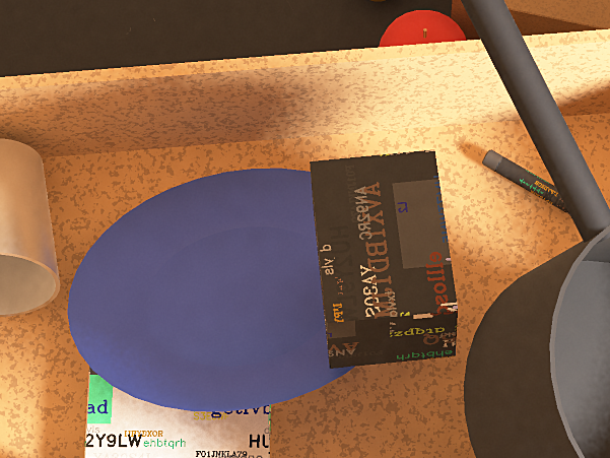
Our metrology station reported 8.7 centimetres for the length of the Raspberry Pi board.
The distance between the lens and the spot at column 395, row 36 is 135.4 centimetres.
